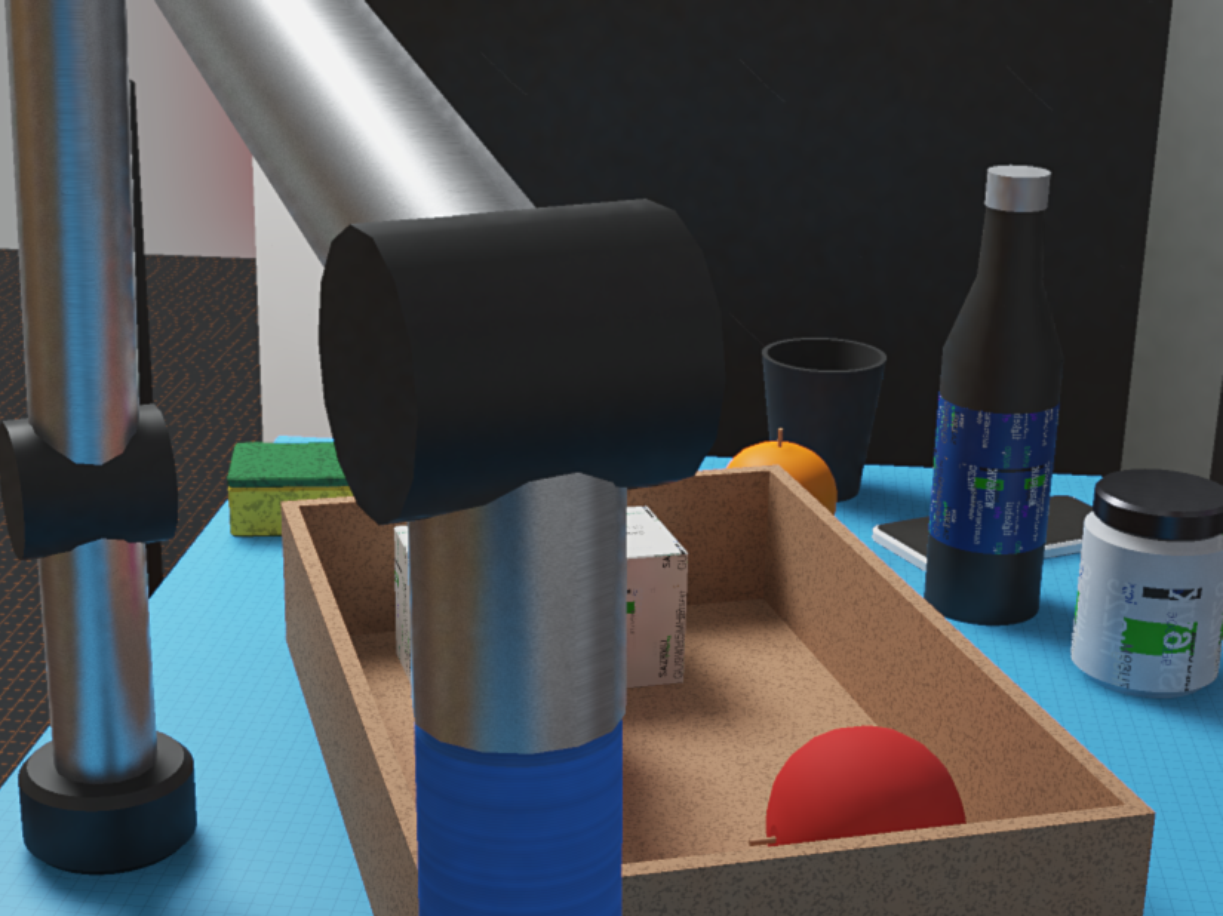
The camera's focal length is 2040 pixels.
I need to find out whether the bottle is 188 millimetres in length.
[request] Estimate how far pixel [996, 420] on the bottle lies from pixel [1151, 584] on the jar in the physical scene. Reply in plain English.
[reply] Roughly 117 millimetres.
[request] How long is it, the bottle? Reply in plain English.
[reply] About 236 millimetres, I think.
